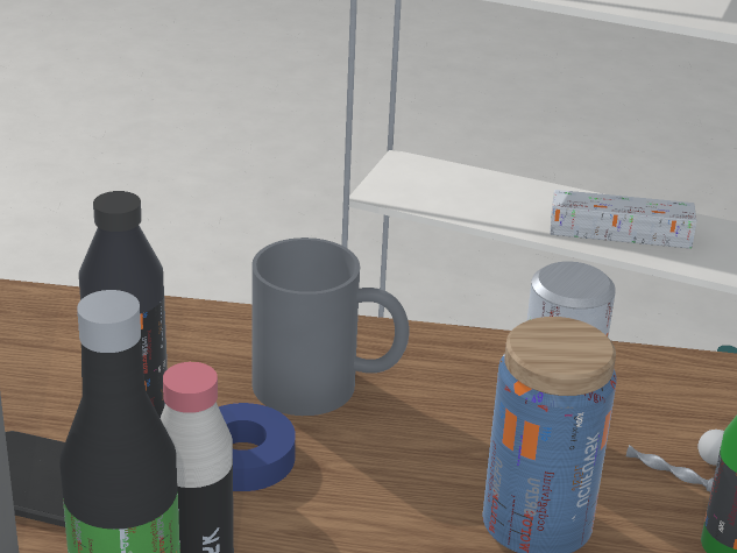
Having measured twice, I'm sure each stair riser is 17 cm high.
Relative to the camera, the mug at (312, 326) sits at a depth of 97 cm.
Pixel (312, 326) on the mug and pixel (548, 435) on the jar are 20 cm apart.
